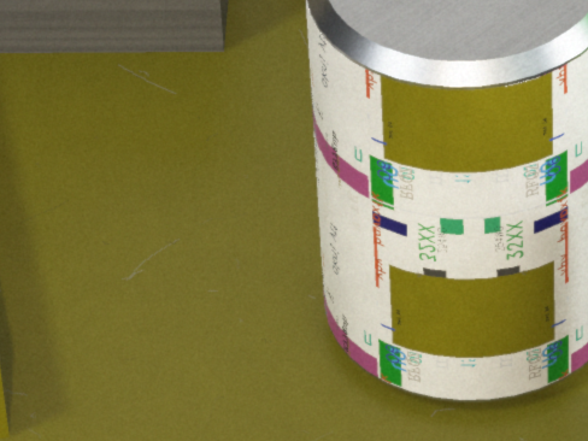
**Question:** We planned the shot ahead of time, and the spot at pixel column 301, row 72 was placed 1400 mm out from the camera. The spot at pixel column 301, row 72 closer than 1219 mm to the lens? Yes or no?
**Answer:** No

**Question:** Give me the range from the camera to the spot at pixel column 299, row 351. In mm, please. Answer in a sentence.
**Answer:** The depth is 1306 mm.

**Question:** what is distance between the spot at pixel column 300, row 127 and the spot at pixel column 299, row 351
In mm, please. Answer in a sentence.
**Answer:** It comes to 102 mm.

